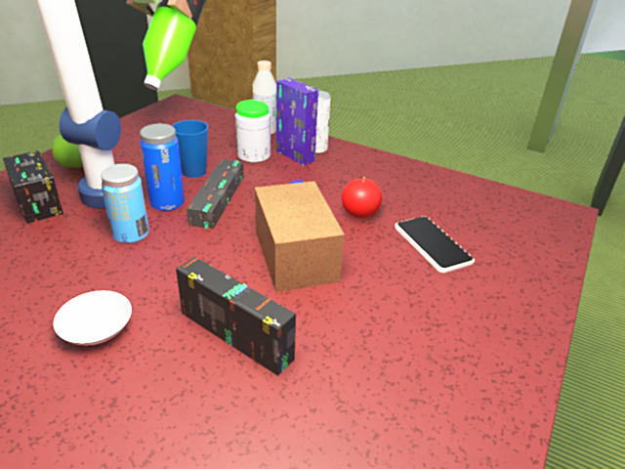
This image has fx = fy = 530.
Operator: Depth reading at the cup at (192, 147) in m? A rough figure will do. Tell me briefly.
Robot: Estimated at 1.06 m.
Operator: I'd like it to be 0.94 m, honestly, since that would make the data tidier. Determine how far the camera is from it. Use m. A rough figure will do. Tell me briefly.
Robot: Its depth is about 1.06 m.
